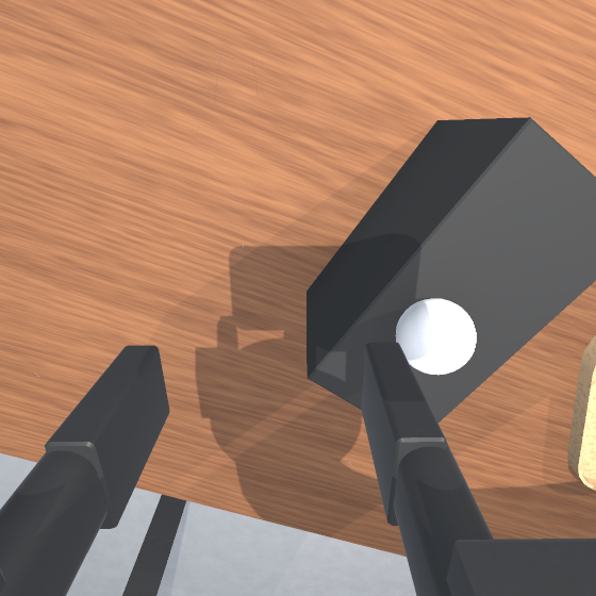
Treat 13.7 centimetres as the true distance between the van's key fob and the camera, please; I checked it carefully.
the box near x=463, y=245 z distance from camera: 12.6 centimetres
